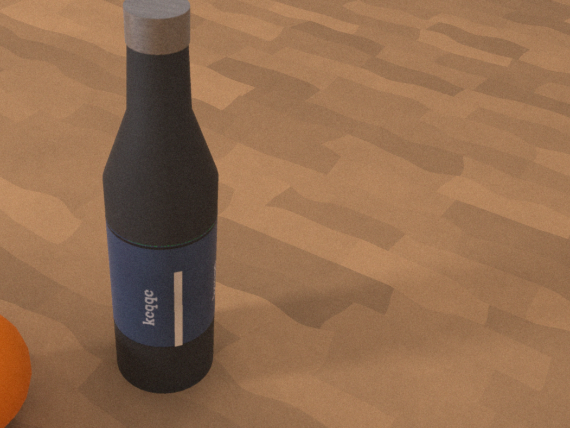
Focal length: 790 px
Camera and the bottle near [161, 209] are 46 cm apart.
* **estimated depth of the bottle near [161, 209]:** 46 cm
